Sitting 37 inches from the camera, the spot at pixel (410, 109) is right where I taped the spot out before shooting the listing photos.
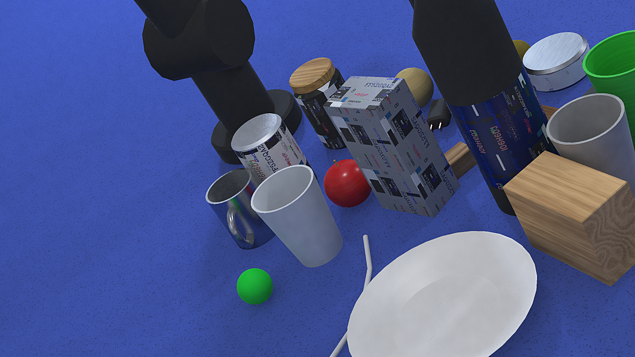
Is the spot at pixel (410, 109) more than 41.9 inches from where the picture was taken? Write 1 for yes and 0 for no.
0
